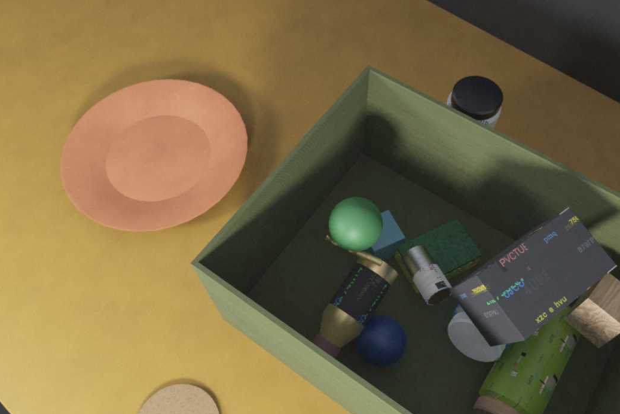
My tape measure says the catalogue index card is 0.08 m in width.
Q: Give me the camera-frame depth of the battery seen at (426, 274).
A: 0.59 m
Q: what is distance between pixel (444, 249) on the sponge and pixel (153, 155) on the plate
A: 0.419 m
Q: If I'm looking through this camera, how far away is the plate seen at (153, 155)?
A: 0.765 m
